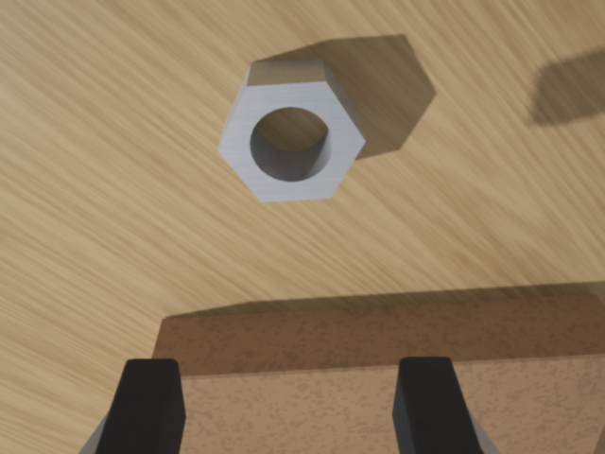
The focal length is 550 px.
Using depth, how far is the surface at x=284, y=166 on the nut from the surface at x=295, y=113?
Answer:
1.5 cm
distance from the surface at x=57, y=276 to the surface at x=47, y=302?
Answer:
1.3 cm
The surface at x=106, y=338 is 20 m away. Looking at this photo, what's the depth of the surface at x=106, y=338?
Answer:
It looks closer to 20 cm, so I'd double-check that 20 m.
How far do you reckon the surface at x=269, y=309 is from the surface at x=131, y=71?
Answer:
9.1 cm
